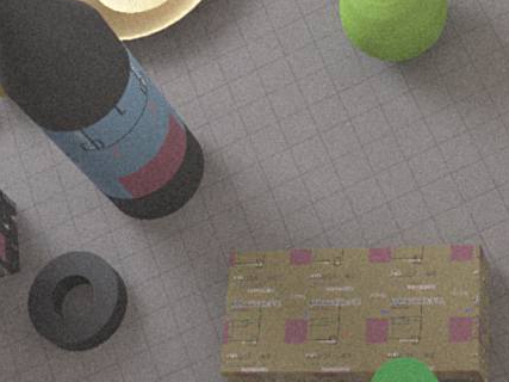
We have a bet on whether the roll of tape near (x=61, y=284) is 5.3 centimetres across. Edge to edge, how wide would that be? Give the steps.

Distance ≈ 103.2 cm
Edge pixels: (42, 336), (112, 267)
Apparent span = sqrt((112 - 42)^2 + (336 - 267)^2) = 98 px
Focal length ≈ 1500 px
True span = distance * apparent span / focal length = 103.2 * 98 / 1500 = 6.7 cm
